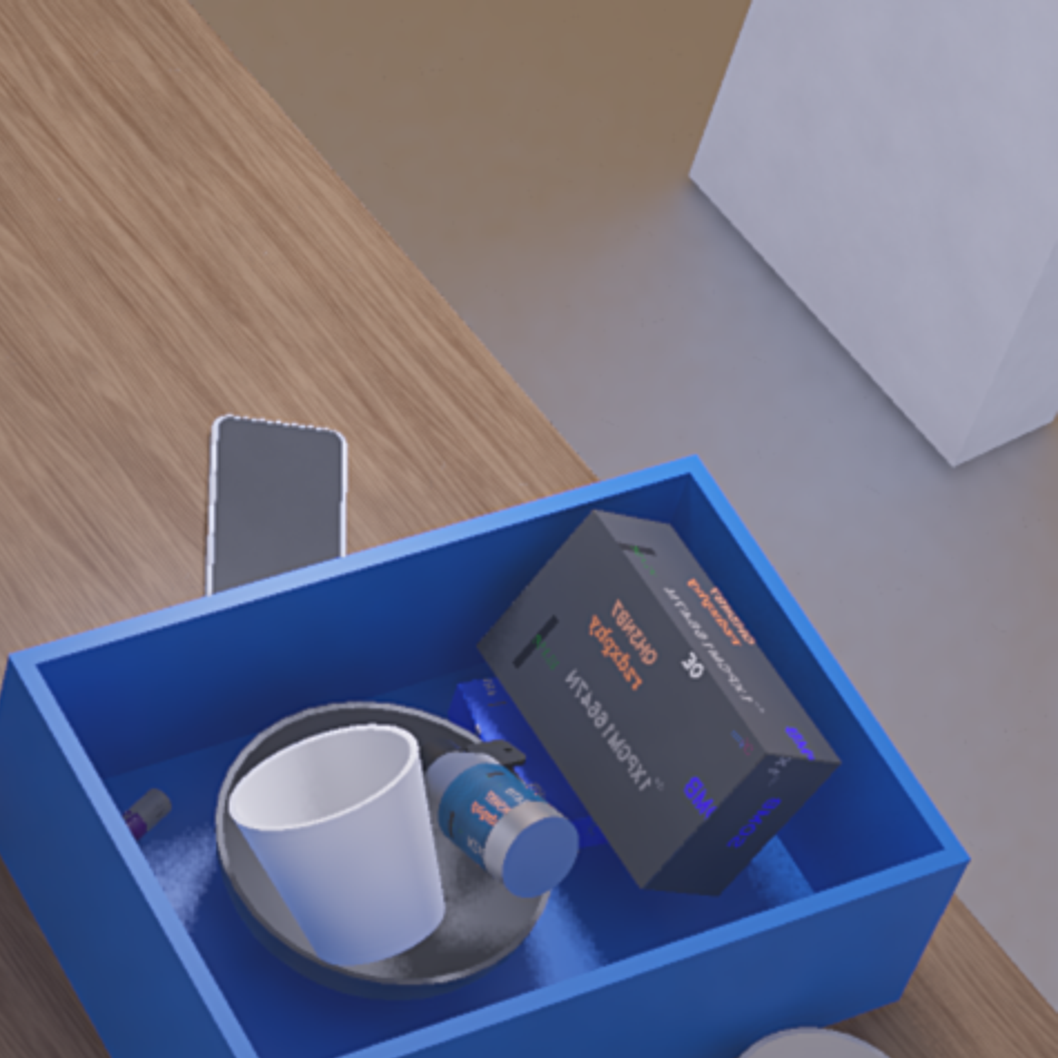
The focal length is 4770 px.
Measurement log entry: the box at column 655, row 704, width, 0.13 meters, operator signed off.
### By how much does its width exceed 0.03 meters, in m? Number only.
0.1

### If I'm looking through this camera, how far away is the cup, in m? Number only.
2.5

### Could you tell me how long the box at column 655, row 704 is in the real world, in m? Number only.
0.2

